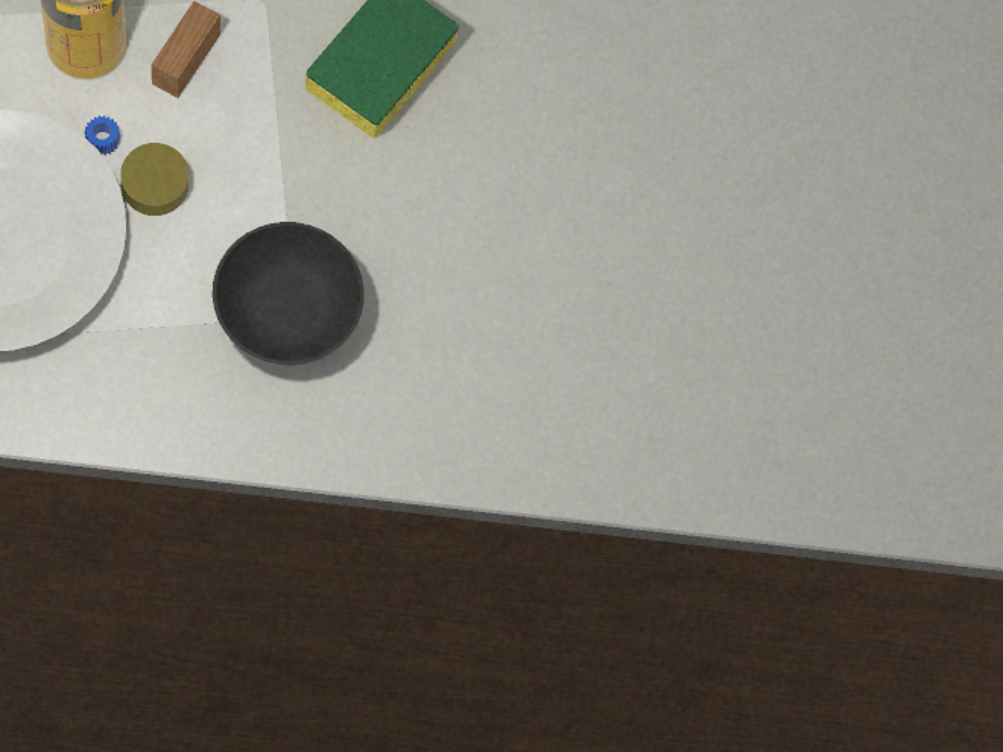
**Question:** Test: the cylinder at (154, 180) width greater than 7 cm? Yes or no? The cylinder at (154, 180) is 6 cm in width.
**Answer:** no

